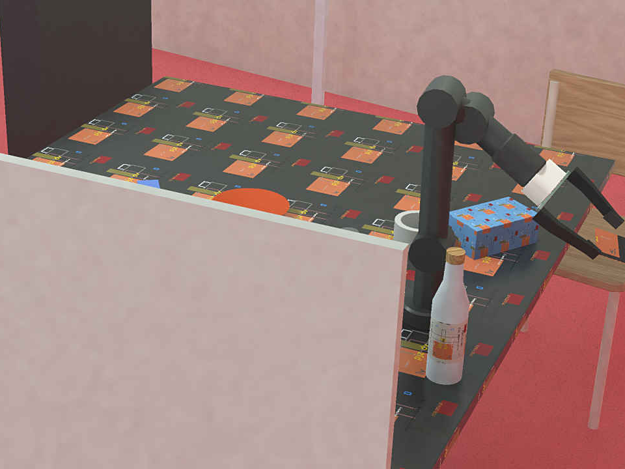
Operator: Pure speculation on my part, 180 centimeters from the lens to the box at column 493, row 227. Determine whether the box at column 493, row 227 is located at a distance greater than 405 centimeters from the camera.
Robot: no
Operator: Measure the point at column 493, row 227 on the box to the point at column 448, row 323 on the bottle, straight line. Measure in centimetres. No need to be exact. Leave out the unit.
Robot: 50
